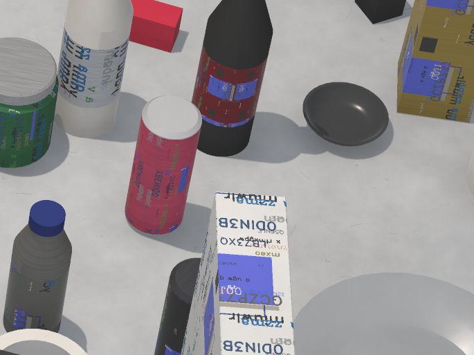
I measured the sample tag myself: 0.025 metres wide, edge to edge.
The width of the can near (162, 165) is 0.05 metres.
